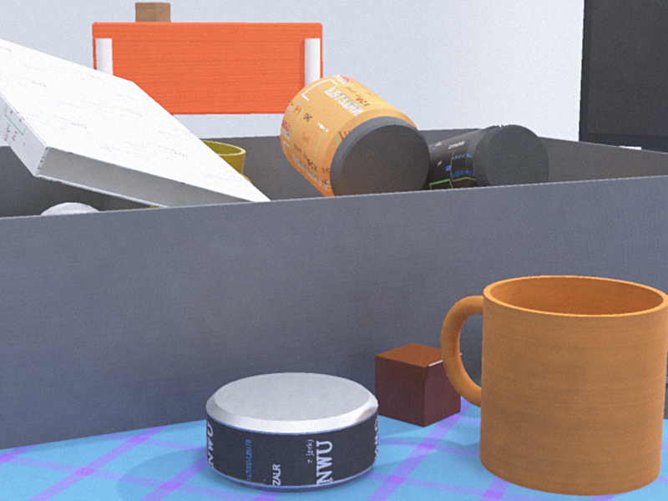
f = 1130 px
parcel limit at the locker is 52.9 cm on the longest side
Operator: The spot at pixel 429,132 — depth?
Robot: 110.9 cm
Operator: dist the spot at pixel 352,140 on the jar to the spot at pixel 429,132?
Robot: 28.9 cm
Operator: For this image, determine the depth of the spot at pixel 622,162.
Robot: 93 cm
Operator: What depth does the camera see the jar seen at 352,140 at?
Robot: 83.5 cm
